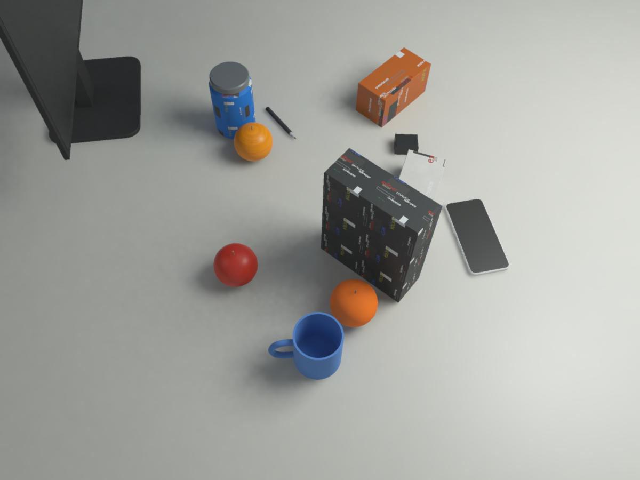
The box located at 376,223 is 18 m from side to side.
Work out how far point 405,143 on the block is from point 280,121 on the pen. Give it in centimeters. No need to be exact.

25 centimetres

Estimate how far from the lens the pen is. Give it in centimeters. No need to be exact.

119 centimetres

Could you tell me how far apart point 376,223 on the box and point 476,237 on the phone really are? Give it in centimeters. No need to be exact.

27 centimetres

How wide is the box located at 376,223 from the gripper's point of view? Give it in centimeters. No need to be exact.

I think there's been a mix-up: it looks like 18 centimetres, not 18 m.

